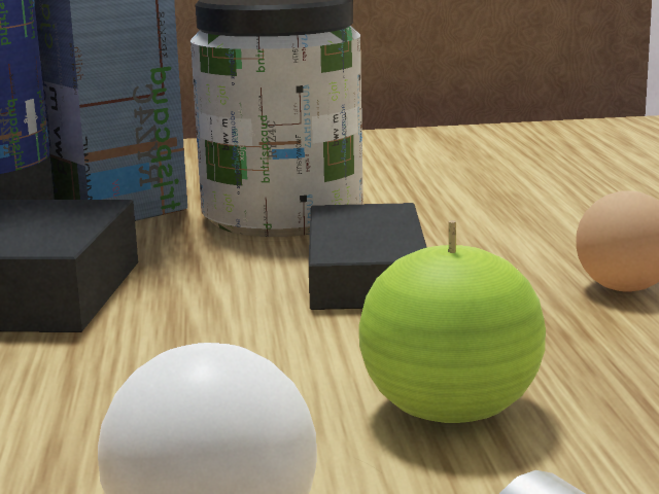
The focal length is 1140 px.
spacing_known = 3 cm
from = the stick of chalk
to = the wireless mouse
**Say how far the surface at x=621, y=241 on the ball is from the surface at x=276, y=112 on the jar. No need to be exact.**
About 18 cm

